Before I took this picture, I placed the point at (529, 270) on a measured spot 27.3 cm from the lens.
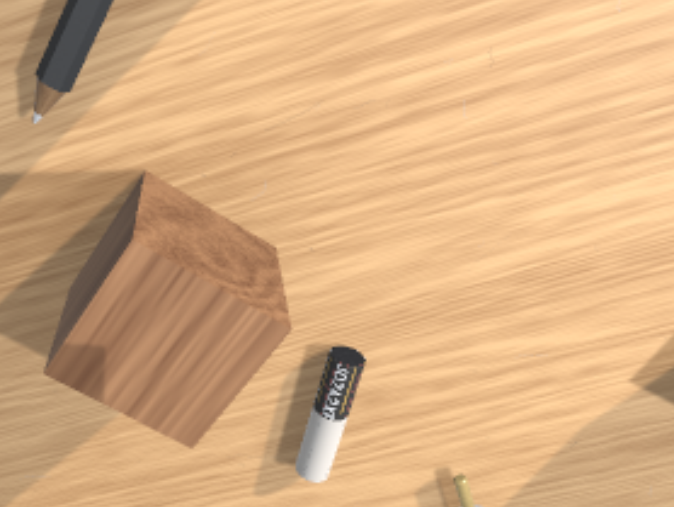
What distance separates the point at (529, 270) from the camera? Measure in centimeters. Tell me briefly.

Seen from the camera, the point at (529, 270) lies at a depth of 27.3 centimetres.

